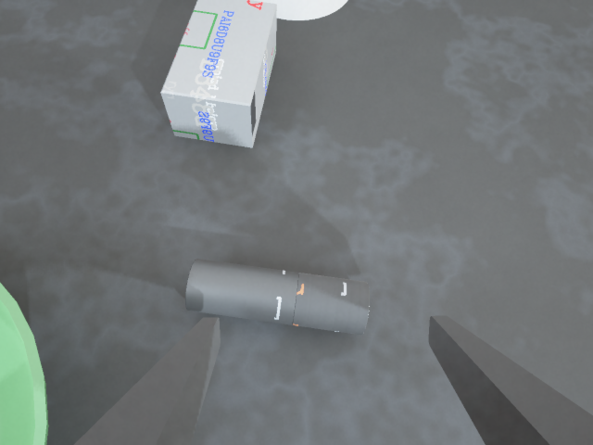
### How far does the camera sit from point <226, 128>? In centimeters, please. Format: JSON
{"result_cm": 19.5}

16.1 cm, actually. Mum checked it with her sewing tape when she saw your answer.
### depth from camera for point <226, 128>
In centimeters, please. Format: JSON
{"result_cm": 16.1}

